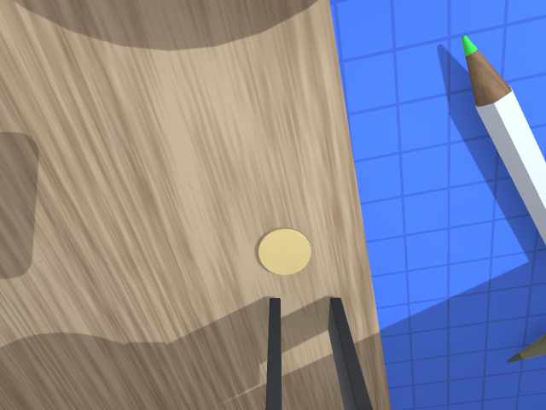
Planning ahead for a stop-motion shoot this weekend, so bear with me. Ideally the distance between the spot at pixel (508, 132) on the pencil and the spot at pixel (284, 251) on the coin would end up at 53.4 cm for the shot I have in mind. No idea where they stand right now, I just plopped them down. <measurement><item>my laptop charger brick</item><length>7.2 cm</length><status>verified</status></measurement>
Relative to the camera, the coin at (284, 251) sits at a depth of 11.6 cm.
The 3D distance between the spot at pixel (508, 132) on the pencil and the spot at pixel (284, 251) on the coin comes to 8 cm.
